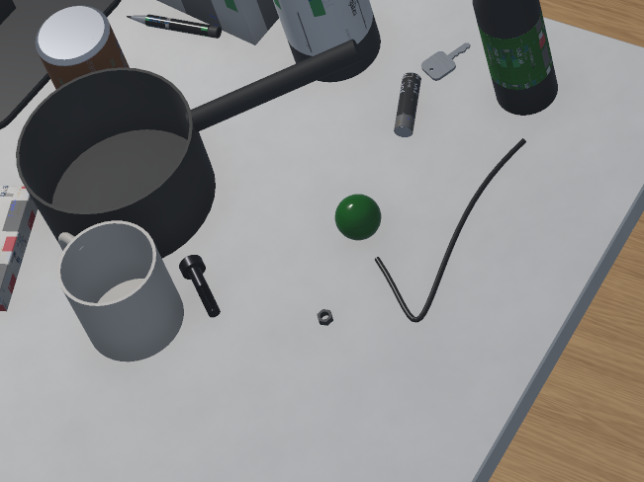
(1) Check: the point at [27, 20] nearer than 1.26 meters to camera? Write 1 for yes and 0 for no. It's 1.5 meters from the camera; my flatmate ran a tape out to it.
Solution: 0
